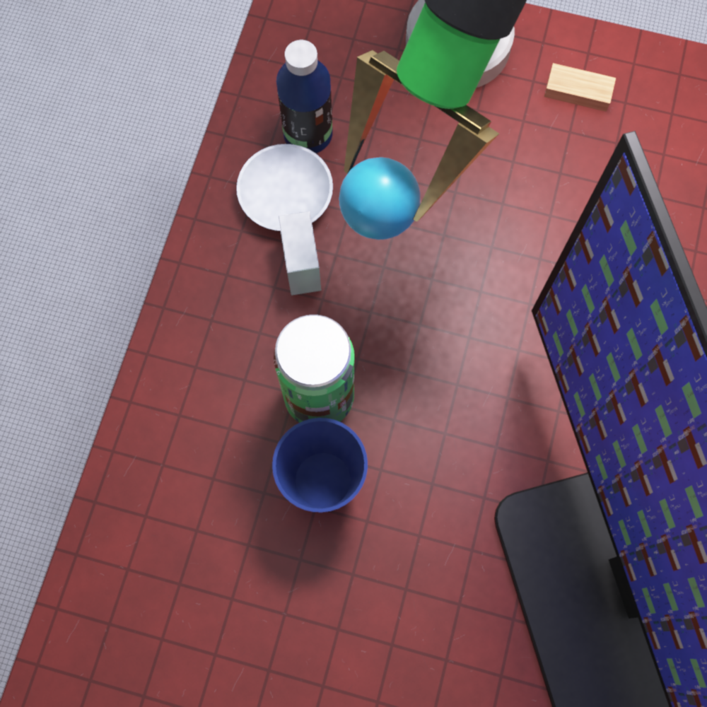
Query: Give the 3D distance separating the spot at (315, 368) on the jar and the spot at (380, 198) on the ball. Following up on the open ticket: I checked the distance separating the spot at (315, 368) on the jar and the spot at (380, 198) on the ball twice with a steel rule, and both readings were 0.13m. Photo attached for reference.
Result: 0.13m
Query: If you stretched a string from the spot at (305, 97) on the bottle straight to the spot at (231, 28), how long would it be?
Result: 1.026m
